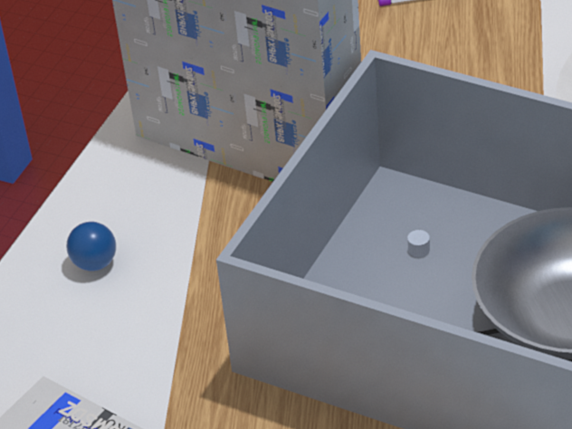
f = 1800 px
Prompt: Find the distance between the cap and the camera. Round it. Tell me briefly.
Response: The cap is at a depth of 1.4 metres.

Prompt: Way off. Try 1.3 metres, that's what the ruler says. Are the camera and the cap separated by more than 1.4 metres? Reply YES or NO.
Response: NO

